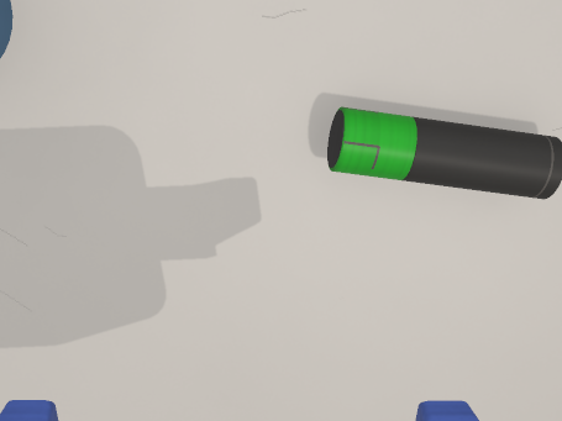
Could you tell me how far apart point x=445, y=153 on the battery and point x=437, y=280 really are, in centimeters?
4 centimeters.

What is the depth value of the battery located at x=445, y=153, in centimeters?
17 centimeters.

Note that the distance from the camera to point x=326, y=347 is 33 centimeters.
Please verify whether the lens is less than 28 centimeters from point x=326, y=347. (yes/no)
No.

